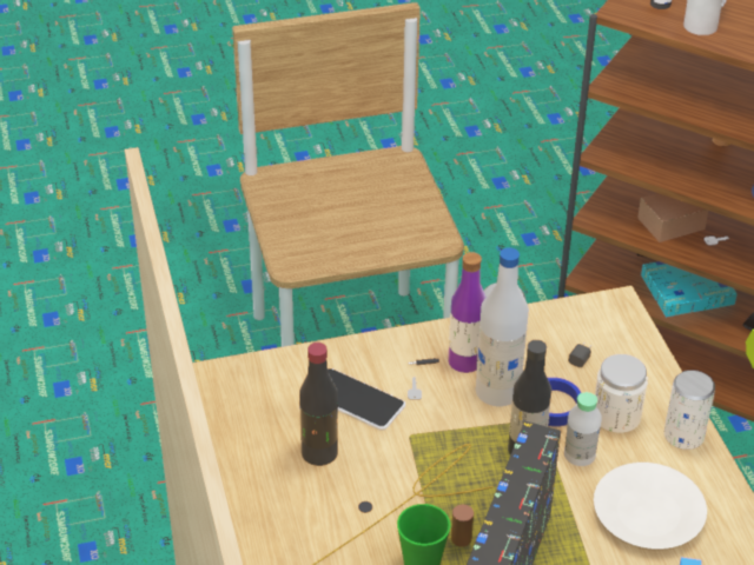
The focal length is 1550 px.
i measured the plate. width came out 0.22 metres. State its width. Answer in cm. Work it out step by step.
Real size ≈ 22.0 cm, as given
There's nothing to calculate: the width is 22.0 cm.
